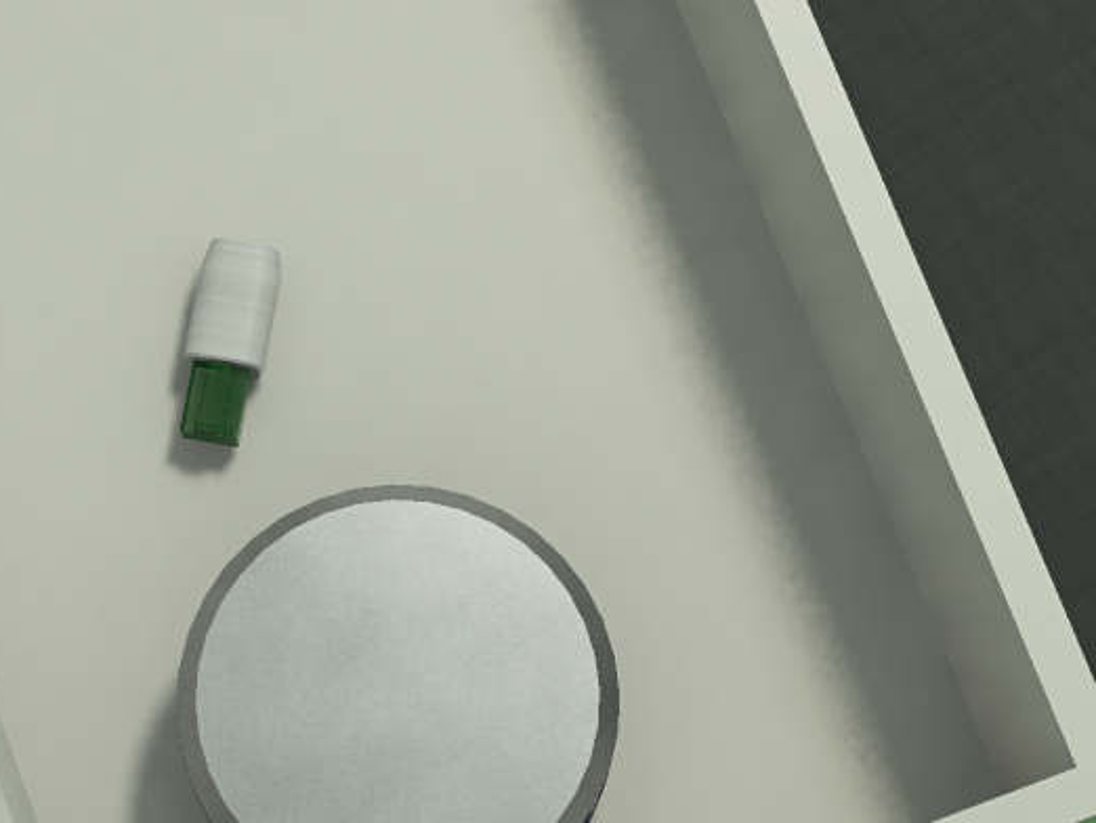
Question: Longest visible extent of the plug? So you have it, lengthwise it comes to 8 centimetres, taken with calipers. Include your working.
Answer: Actual span = 8.0 cm (as stated)
There's nothing to calculate: the length is 8.0 cm.
